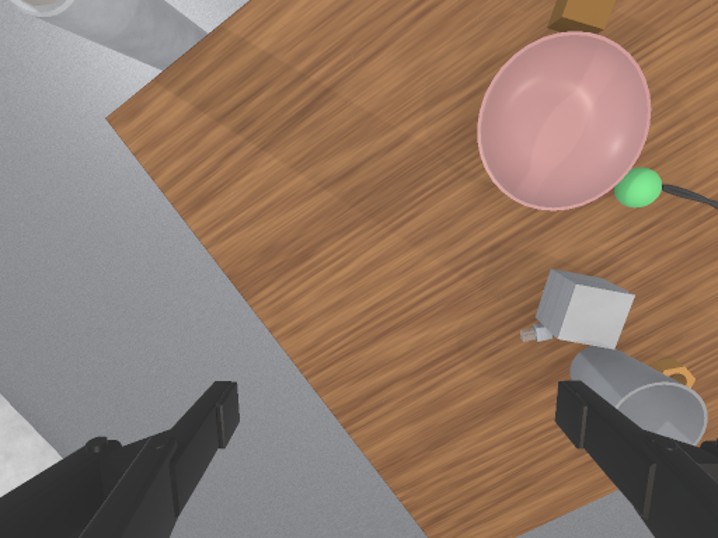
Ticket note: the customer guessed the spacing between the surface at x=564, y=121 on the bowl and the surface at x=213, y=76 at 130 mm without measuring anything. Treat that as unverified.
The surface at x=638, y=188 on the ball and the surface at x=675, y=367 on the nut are 218 mm apart.
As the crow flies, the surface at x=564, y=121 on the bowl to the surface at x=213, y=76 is 358 mm.
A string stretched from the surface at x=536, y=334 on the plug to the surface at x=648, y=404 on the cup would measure 135 mm.
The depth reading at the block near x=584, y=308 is 406 mm.
